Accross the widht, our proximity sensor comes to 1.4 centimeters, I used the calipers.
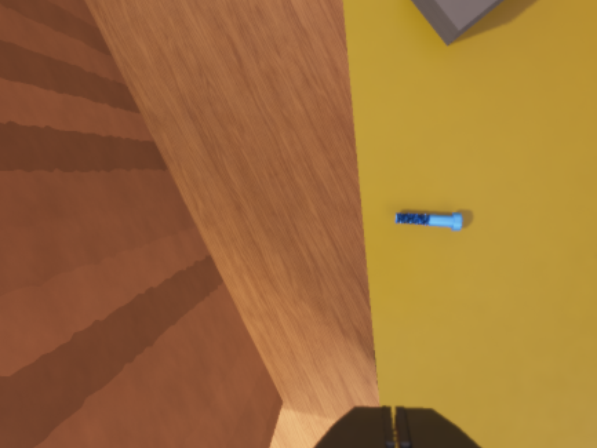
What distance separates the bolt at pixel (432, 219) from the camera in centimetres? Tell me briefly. The distance between the lens and the bolt at pixel (432, 219) is 27.1 cm.
